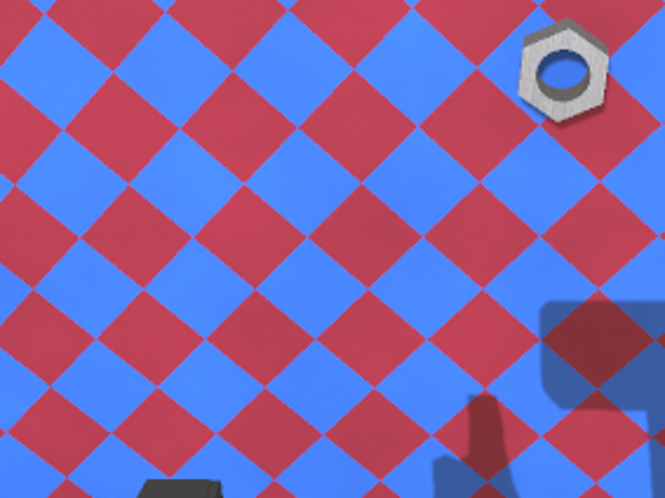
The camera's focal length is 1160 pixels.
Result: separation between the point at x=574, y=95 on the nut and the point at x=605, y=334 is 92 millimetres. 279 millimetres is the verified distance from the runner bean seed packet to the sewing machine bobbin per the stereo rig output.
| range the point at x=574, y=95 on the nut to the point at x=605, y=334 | 92 millimetres |
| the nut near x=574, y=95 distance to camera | 353 millimetres |
